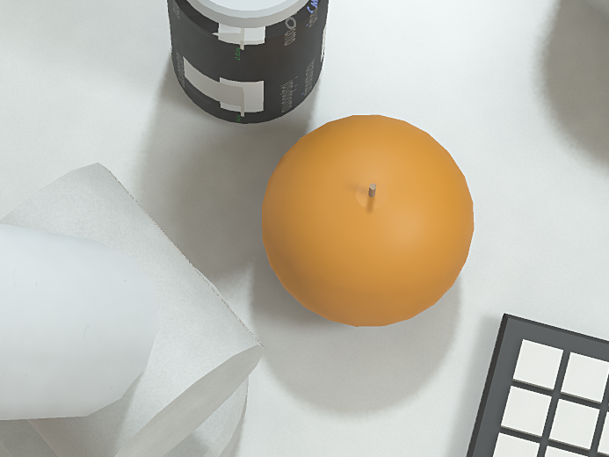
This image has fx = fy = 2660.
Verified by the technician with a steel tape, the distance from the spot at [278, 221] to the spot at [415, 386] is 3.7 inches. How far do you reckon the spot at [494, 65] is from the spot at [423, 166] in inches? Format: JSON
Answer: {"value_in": 3.9}
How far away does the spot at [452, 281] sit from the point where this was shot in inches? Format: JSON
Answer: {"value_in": 39.6}
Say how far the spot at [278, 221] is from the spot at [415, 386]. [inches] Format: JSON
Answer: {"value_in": 3.7}
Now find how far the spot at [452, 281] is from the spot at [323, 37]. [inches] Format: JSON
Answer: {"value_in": 4.2}
